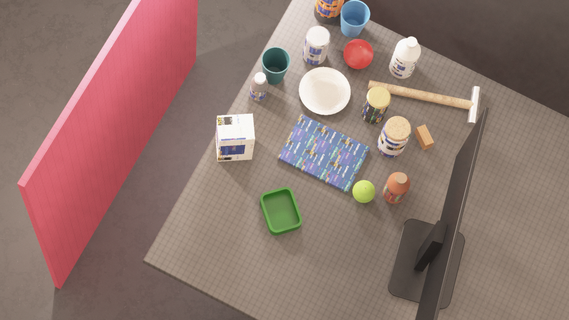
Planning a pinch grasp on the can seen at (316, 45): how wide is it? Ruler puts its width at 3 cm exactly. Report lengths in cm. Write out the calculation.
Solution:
Physical size = 3.0 cm (your figure)
So the width is 3.0 cm.
